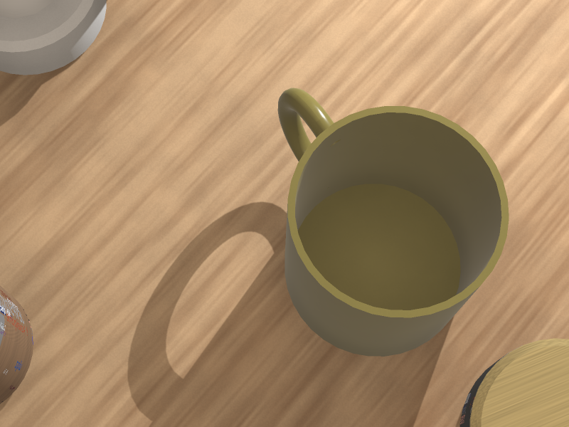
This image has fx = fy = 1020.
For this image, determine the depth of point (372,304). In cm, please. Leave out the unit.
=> 50.1
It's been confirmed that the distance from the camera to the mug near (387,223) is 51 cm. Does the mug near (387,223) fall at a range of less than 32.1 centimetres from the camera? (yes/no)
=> no
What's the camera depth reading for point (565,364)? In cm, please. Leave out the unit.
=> 46
